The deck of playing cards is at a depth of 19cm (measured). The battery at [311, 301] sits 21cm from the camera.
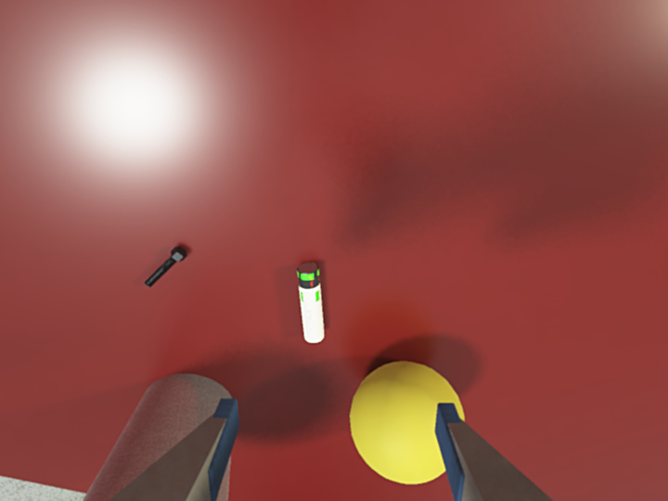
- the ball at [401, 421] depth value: 20cm.
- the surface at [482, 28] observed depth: 16.1cm.
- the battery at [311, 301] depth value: 21cm.
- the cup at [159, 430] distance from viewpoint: 20.8cm.
